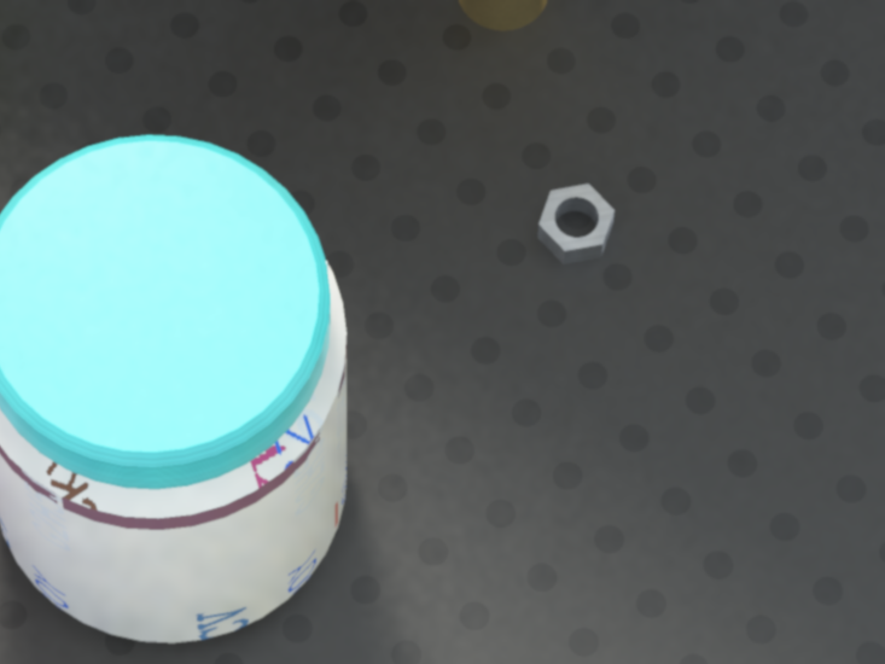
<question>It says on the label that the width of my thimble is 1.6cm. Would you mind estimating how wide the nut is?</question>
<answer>1.3cm.</answer>
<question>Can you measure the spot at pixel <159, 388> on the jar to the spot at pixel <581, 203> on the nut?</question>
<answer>13.9cm.</answer>
